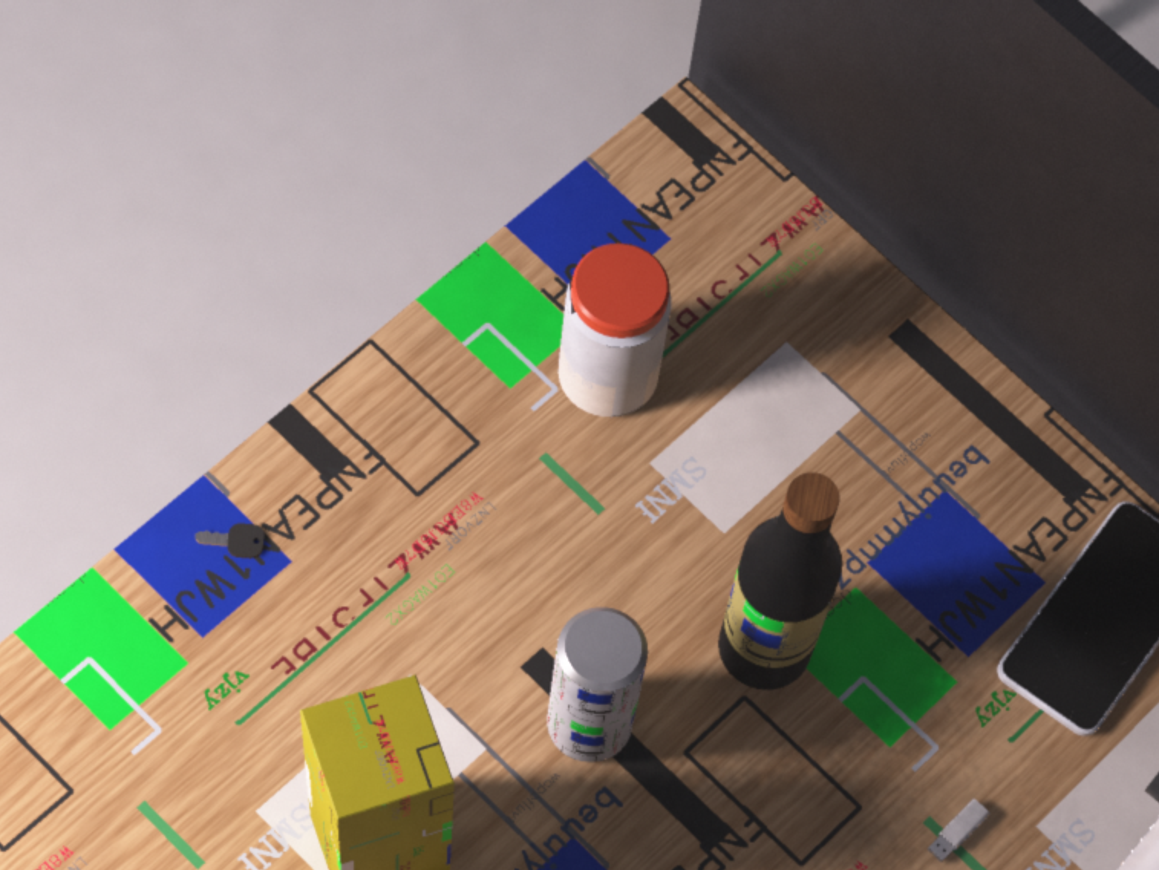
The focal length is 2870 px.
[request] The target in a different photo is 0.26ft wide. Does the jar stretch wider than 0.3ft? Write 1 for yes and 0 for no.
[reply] 0
